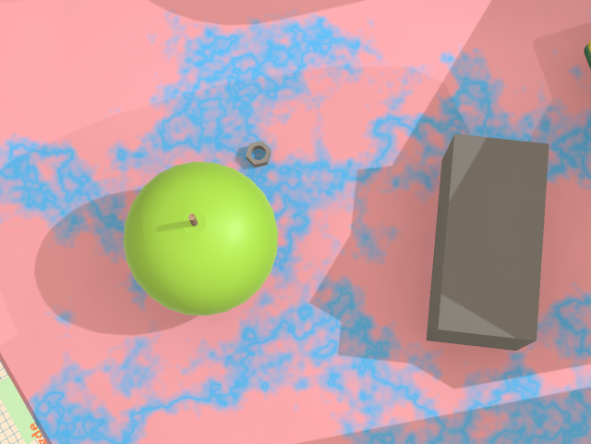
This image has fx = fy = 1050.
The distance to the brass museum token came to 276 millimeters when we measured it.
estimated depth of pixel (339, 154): 456 millimeters
